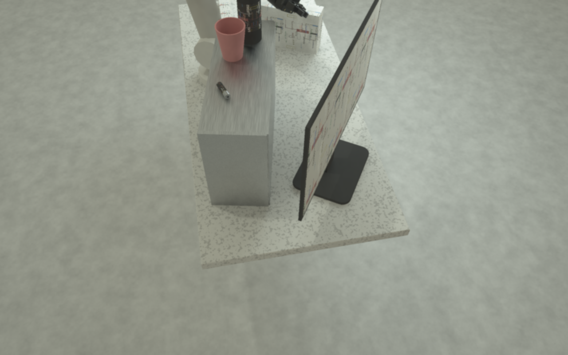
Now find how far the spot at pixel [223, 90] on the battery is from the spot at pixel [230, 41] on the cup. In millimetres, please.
The distance is about 126 millimetres.
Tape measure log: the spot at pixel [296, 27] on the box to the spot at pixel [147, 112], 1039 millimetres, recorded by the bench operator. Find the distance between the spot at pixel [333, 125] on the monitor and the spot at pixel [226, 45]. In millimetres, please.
It comes to 319 millimetres.
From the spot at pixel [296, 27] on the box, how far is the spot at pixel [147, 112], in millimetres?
It comes to 1039 millimetres.
